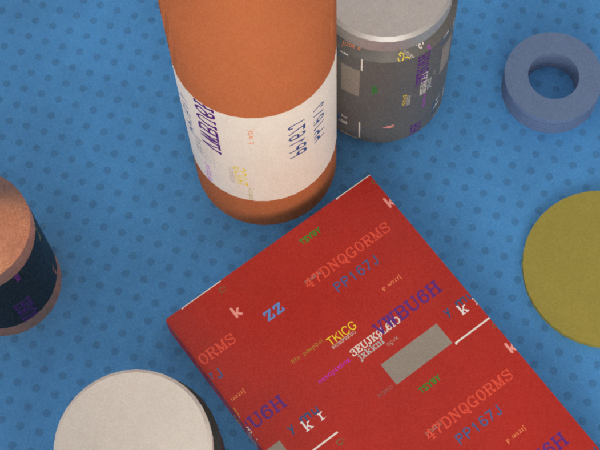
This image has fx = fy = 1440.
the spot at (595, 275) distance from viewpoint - 87.1 centimeters
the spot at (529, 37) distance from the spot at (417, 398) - 24.7 centimeters
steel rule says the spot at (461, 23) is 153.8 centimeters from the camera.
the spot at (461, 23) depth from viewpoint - 153.8 centimeters
